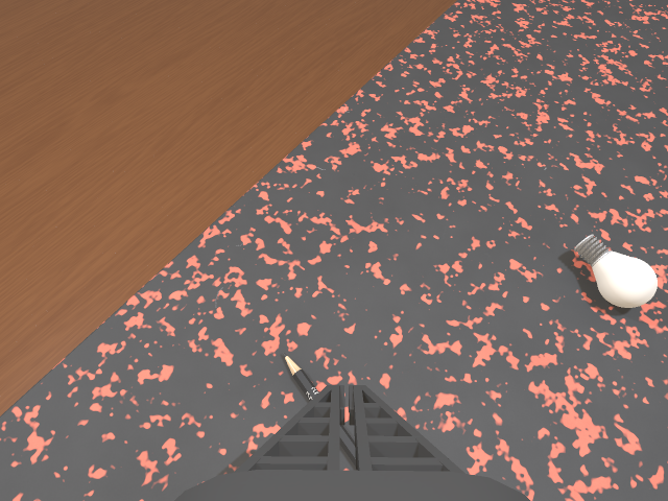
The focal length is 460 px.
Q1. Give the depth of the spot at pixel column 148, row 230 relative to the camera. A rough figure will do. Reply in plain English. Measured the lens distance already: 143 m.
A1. Roughly 143 cm. The 143 m figure must have the wrong number or unit.

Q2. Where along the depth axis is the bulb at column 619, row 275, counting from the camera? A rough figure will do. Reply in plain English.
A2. About 30 cm from the camera.

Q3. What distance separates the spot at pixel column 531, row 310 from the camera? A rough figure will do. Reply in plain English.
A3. Around 31 cm.

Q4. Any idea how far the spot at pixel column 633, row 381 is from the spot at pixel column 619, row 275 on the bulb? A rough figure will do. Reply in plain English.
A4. About 7 cm.

